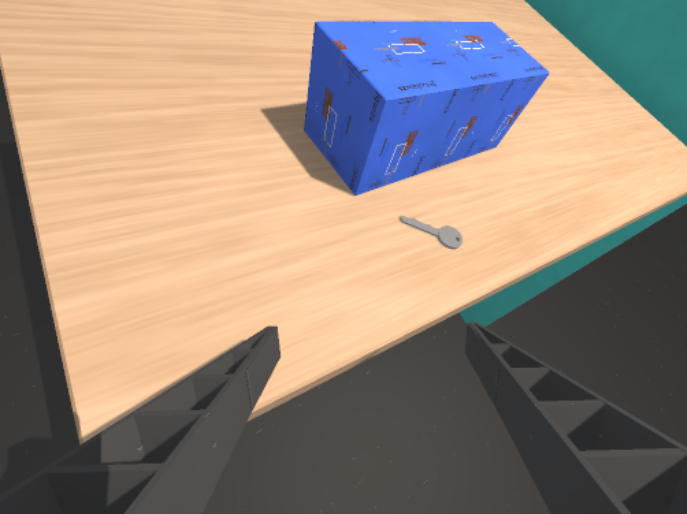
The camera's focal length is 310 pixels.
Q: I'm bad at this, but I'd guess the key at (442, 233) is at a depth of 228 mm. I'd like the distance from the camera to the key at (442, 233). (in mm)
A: 244
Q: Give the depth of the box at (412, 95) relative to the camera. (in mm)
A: 194
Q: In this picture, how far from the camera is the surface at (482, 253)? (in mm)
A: 245
